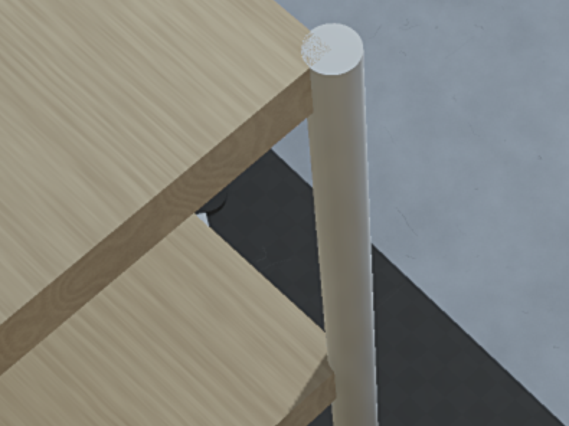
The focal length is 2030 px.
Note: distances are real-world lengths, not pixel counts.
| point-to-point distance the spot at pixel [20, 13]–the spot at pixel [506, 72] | 117 cm. |
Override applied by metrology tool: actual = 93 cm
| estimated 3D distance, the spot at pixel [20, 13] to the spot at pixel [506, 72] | 93 cm. |
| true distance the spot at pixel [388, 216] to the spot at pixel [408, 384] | 63 cm. |
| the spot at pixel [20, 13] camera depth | 34 cm. |
